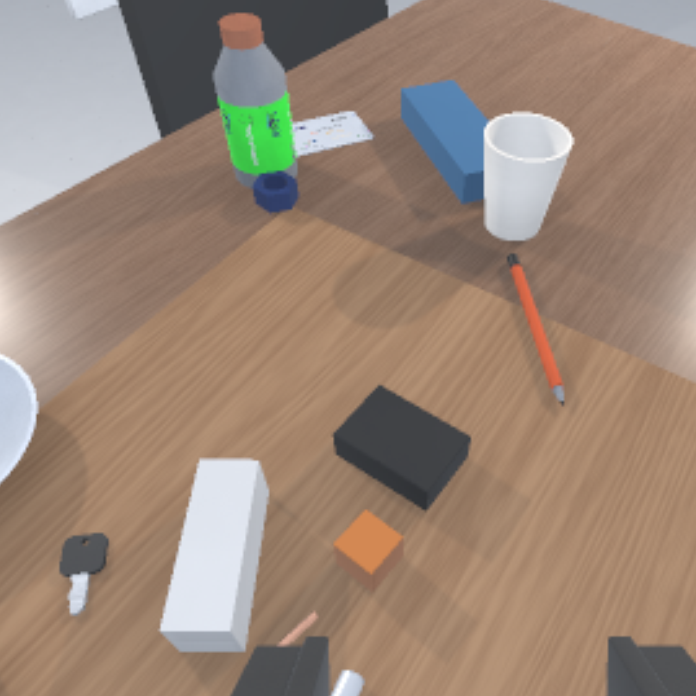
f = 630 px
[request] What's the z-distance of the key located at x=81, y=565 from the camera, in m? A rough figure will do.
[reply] About 0.35 m.
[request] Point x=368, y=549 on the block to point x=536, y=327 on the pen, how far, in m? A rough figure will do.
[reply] My estimate is 0.21 m.
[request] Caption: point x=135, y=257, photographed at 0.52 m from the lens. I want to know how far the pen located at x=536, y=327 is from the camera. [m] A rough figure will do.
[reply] The depth is 0.44 m.
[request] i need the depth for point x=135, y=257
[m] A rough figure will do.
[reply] That's 0.52 m.
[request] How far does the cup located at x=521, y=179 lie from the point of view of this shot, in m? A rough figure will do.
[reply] The depth is 0.46 m.
